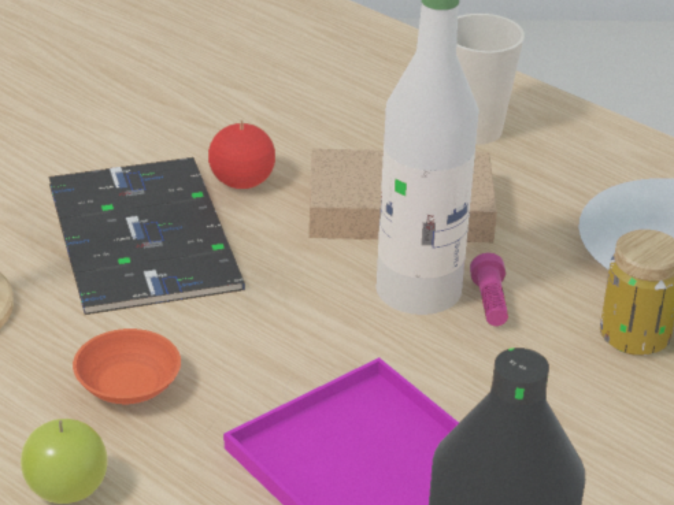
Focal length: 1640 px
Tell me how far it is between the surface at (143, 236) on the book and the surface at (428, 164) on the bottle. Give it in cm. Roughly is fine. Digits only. 30
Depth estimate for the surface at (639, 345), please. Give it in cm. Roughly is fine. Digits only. 138
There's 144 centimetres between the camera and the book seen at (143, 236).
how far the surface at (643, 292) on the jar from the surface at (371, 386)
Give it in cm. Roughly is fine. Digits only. 23
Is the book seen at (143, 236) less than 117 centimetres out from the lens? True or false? False.
